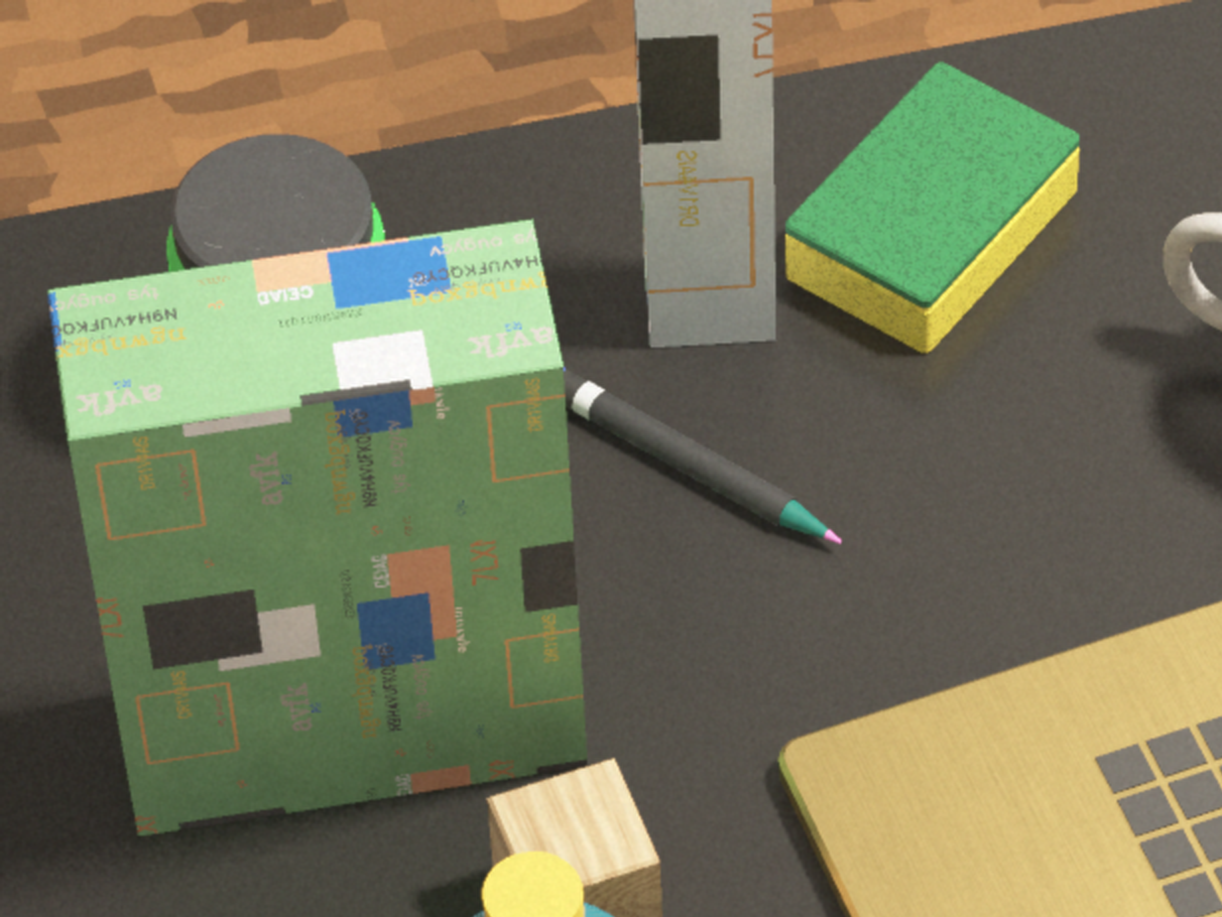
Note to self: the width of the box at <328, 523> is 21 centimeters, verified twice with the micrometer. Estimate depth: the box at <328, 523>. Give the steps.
Real span = 21.0 cm (from the question)
Edge pixels: (90, 563), (571, 492)
Span in the image = √((571 - 90)² + (563 - 492)²) = 486 px
Focal length ≈ 5490 px
Depth = focal length × real span / span in the image = 5490 × 21.0 / 486 = 237.2 cm
